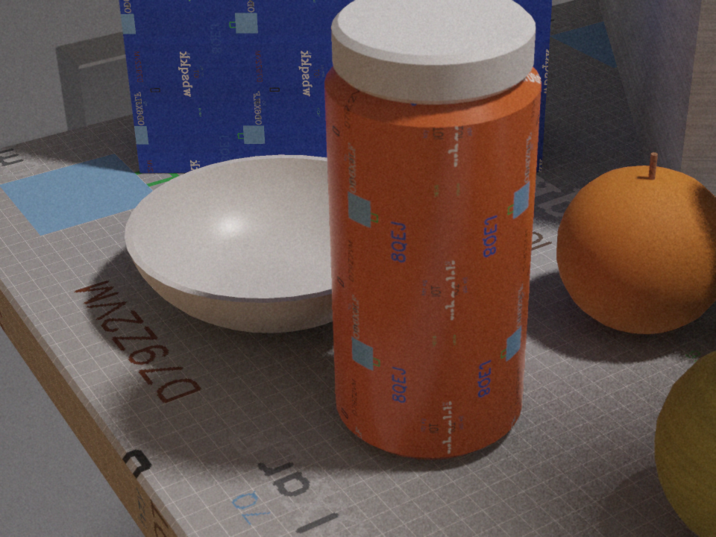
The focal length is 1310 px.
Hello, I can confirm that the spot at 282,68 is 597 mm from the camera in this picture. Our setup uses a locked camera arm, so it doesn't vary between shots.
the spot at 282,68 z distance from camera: 597 mm.
